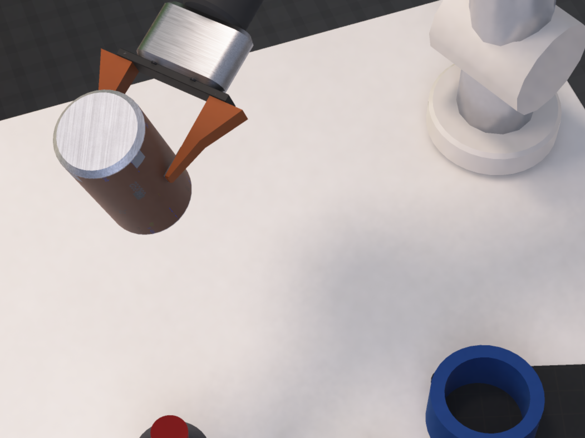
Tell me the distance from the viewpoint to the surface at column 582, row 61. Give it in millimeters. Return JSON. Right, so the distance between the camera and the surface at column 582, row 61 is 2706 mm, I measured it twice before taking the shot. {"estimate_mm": 2706}
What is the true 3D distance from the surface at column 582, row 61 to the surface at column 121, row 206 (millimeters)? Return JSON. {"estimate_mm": 1781}
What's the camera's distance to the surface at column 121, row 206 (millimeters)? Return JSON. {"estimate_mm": 1068}
